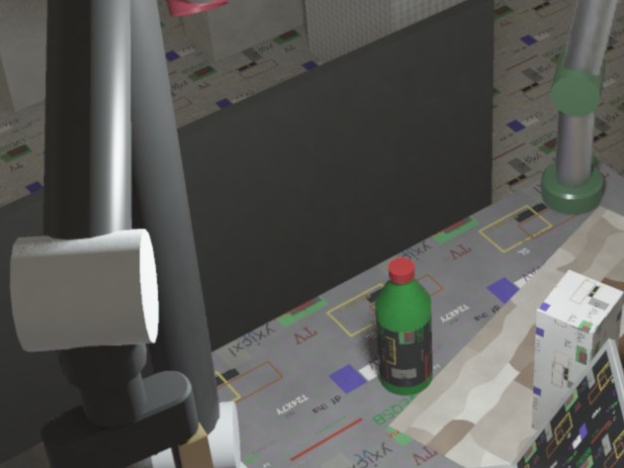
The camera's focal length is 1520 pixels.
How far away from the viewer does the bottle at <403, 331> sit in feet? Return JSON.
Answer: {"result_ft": 5.8}
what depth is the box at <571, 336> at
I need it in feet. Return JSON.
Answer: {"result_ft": 5.5}
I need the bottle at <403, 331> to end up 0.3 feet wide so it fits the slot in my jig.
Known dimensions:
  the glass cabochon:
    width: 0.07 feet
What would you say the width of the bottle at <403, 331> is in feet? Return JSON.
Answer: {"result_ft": 0.2}
